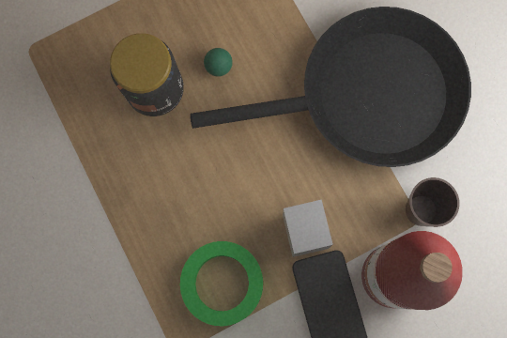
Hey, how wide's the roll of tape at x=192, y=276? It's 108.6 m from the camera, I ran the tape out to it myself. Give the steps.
108.6 m can't be right, so I'll go by the picture.
Depth ≈ 108.6 cm
Endpoints: (180, 283), (262, 283)
Span in pixels = 262 - 180 = 82 px
Focal length ≈ 780 px
Physical span = depth * span in pixels / focal length = 108.6 * 82 / 780 = 11.4 cm
